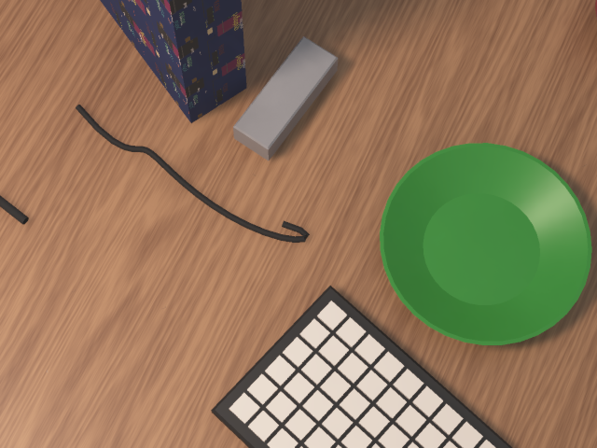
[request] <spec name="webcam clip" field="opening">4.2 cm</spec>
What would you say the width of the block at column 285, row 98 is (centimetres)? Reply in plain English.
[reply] 3.7 cm wide.
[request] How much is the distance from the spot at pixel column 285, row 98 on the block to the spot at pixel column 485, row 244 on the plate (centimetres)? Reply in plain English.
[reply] Estimated: 19.4 cm.
